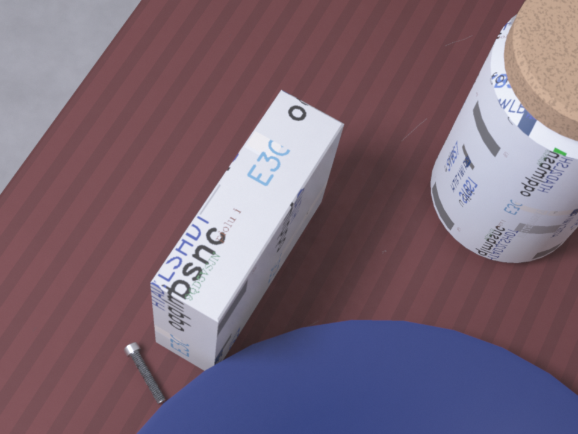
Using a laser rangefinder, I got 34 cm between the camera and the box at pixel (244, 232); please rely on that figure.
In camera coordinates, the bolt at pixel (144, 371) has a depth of 38 cm.
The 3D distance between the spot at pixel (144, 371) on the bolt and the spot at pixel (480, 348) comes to 13 cm.
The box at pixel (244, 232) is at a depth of 34 cm.
